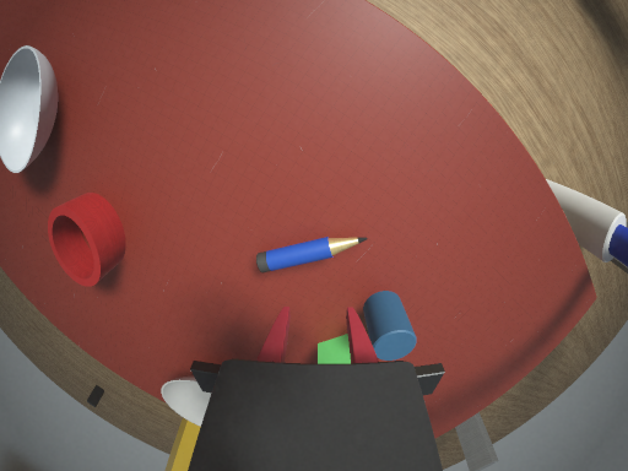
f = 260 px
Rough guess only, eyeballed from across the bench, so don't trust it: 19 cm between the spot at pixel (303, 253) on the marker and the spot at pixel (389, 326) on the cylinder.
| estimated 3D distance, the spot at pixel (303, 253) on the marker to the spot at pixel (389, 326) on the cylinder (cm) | 10 |
